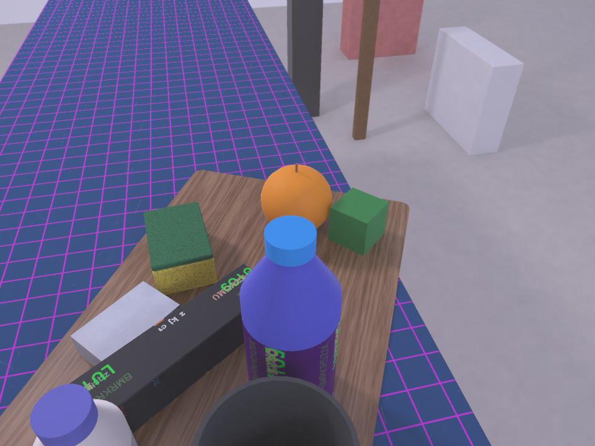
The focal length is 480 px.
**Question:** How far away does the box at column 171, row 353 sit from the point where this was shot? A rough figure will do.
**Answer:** The depth is 36cm.

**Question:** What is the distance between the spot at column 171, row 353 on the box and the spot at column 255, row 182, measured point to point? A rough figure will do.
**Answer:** I'd say 29cm.

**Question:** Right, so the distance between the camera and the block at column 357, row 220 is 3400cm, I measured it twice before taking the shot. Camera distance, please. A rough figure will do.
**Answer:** 3400cm can't be right. It looks like about 48cm.

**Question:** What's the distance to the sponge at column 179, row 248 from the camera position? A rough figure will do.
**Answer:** Its depth is about 45cm.

